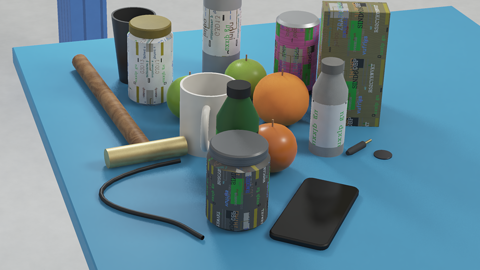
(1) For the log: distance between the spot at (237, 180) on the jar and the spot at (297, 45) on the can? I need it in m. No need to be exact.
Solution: 0.4
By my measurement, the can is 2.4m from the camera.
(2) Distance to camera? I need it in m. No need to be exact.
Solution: 2.4
